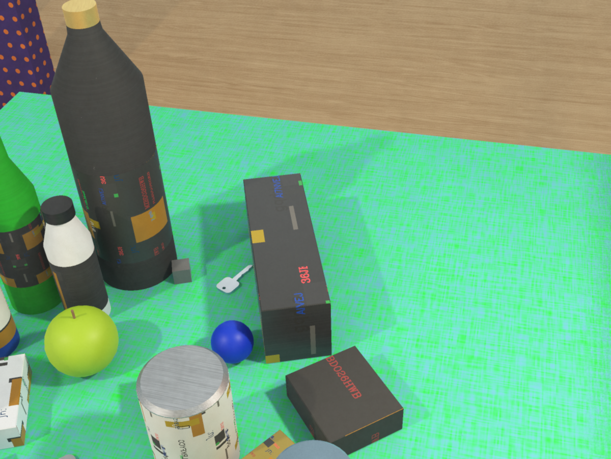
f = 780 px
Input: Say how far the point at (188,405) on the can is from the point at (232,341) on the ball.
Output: 151 mm
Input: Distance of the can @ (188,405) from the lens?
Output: 597 mm
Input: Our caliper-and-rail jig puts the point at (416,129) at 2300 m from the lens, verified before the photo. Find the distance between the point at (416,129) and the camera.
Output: It looks closer to 2275 mm, so I'd double-check that 2300 m.
